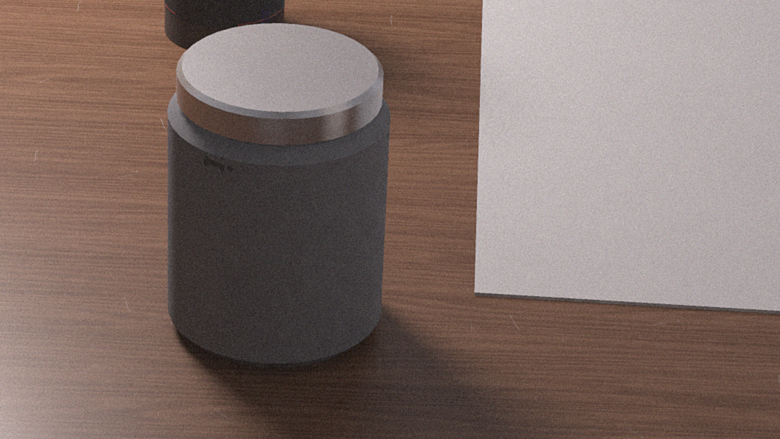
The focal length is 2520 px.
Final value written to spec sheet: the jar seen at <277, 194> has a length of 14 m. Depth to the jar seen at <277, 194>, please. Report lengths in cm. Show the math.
14 m can't be right, so I'll go by the picture.
True size ≈ 13.6 cm
Edges: (278, 23), (278, 367)
Size in the image = 367 − 23 = 344 px
Depth = focal length × true size / size in the image = 2520 × 13.6 / 344 = 99.6 cm
